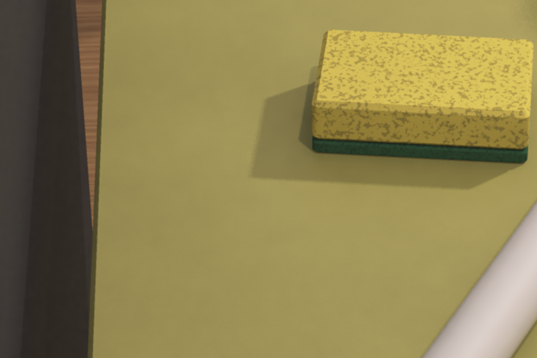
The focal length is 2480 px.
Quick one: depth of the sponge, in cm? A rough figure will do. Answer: 97 cm
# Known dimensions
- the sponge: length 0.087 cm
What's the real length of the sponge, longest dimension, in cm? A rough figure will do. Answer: That 0.087 cm doesn't fit this picture. I'd estimate 8 cm.
